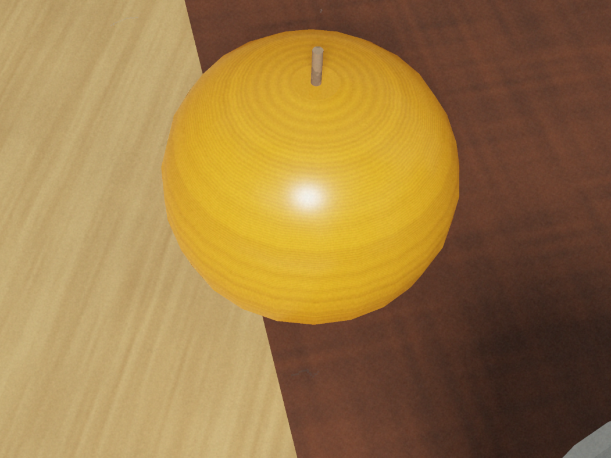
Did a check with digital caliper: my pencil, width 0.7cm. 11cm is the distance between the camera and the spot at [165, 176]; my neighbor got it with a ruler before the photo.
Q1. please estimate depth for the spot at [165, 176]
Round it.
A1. 11cm.

